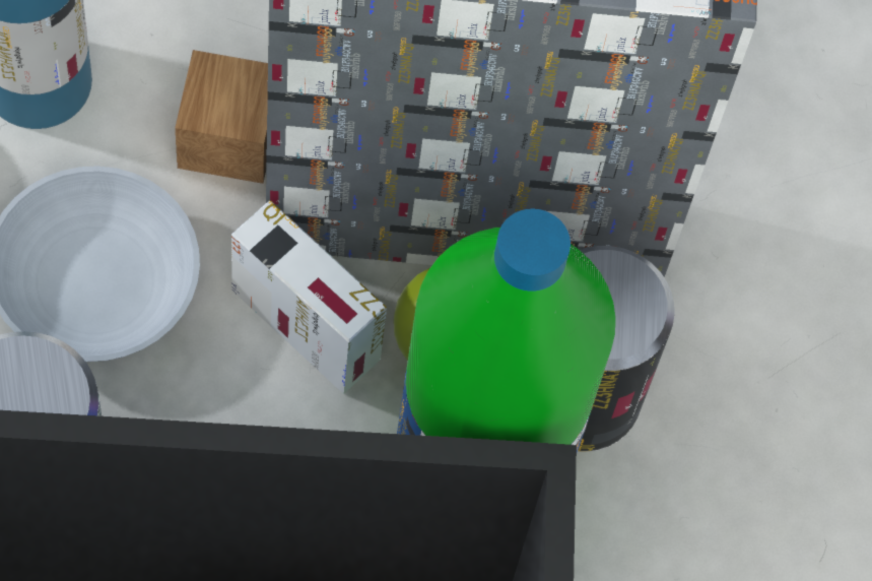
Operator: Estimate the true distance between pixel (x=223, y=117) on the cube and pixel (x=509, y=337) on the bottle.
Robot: 33.3 cm.
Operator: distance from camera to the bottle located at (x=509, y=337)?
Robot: 110.6 cm.
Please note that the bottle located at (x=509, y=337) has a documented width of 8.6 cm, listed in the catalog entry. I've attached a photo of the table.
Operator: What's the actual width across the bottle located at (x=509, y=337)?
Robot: 8.6 cm.
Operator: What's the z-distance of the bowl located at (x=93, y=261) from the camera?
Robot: 139.3 cm.
